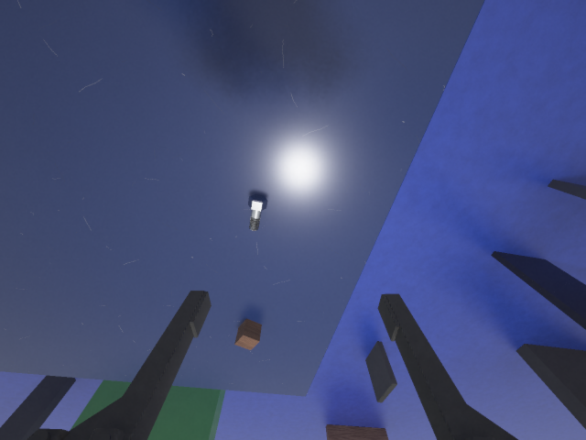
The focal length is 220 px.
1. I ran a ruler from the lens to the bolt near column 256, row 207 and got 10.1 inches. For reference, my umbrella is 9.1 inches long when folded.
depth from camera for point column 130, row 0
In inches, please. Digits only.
7.2
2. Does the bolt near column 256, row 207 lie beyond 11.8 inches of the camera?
No
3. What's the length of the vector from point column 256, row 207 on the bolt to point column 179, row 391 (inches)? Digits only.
49.1
